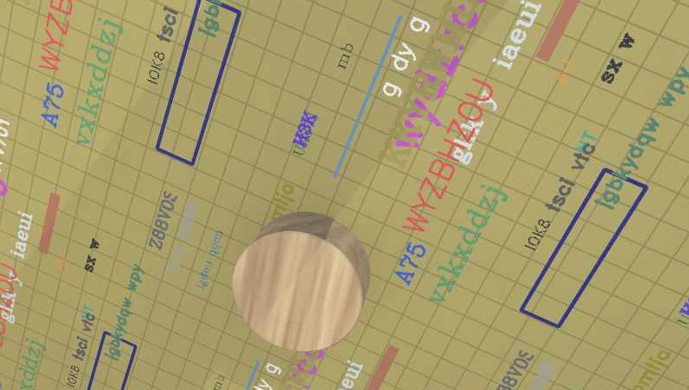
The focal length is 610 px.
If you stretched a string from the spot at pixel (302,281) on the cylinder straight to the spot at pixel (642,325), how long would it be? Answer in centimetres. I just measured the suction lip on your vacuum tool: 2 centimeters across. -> 12.4
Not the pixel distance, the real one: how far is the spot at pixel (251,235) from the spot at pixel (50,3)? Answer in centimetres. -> 11.3
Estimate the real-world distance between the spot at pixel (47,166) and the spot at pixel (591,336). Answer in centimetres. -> 22.1
